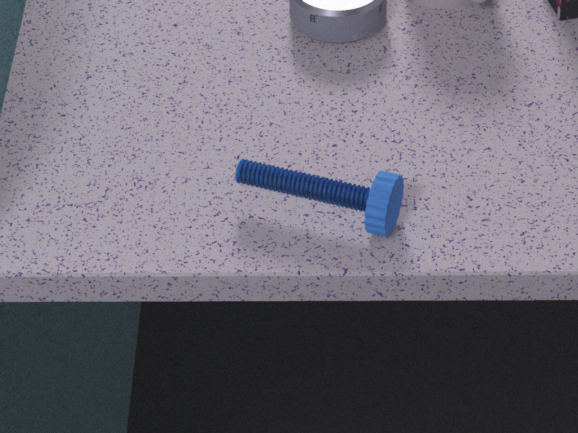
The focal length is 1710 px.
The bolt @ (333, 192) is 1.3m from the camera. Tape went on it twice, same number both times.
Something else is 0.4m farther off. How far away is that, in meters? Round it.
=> 1.7m
